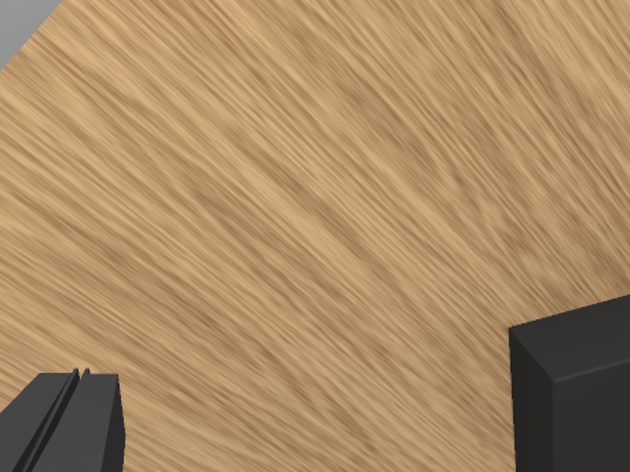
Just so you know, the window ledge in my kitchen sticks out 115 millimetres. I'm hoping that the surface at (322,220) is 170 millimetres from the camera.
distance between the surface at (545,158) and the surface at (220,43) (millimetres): 104
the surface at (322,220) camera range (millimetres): 201
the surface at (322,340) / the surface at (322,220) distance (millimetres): 43
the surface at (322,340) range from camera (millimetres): 219
